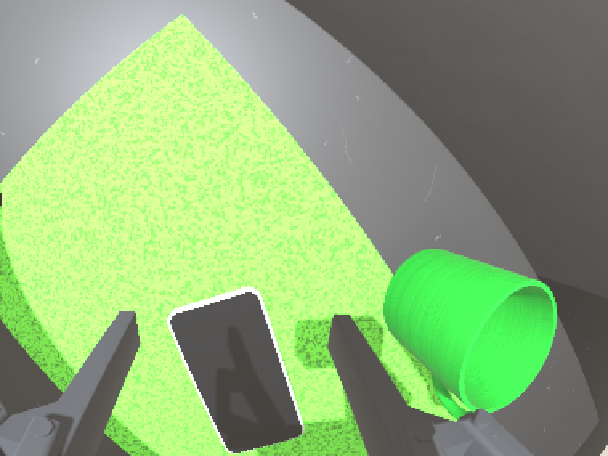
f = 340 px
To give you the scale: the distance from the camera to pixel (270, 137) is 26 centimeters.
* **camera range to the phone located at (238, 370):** 27 centimeters
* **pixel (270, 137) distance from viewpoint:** 26 centimeters
